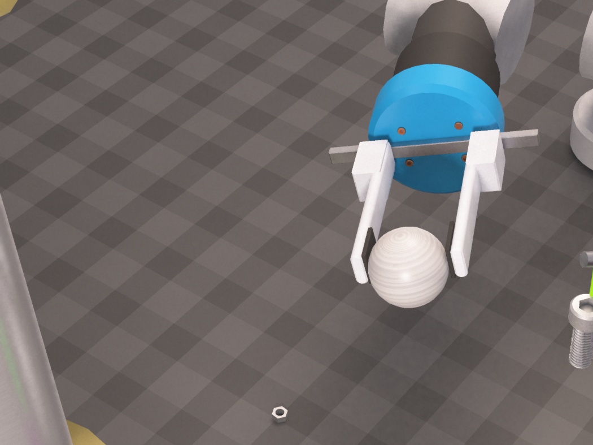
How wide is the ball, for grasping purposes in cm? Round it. Looks like 4 cm.
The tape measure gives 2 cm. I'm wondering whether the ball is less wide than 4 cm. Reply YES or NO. YES
